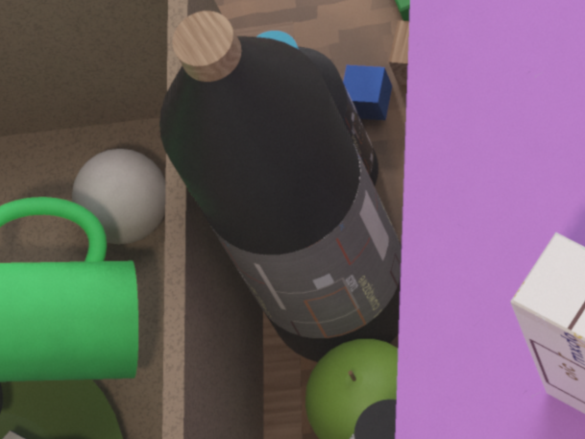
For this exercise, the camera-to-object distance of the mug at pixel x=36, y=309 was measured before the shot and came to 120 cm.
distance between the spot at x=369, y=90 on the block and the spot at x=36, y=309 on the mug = 22 cm
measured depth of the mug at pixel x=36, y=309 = 120 cm
